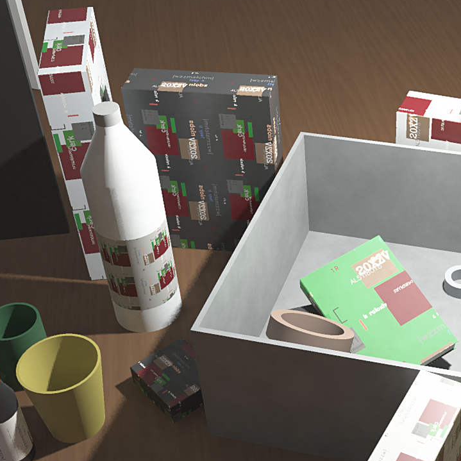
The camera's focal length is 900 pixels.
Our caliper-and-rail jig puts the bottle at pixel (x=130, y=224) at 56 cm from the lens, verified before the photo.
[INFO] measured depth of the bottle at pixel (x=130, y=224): 56 cm
